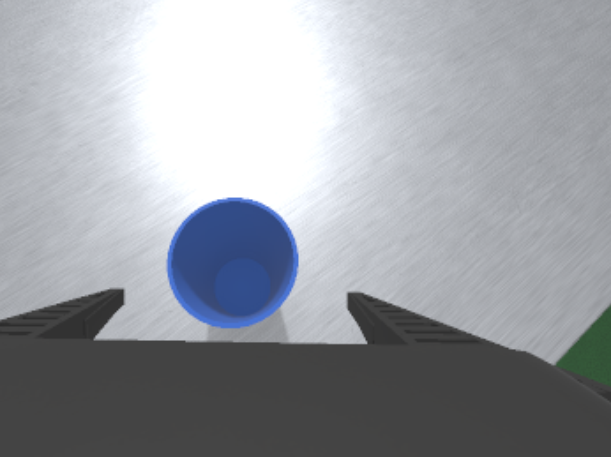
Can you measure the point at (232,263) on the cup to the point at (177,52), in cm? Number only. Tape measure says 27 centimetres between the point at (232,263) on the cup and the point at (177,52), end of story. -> 27
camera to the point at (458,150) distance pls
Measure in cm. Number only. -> 34.7
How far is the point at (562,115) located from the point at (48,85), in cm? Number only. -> 56.3
